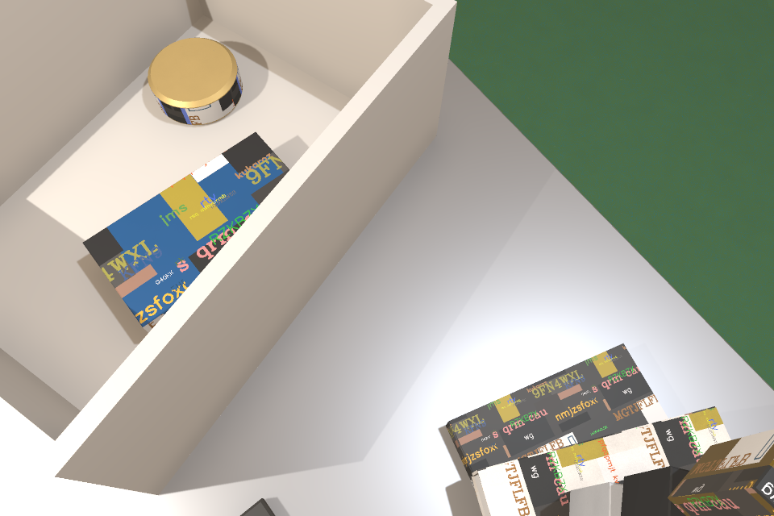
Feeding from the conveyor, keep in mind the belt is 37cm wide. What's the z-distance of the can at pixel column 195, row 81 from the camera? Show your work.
Real size ≈ 8.3 cm
Endpoints: (156, 101), (236, 61)
Apparent size = √((236 - 156)² + (101 - 61)²) = 89 px
Focal length ≈ 620 px
Distance = focal length · real size / apparent size = 620 · 8.3 / 89 = 57.8 cm
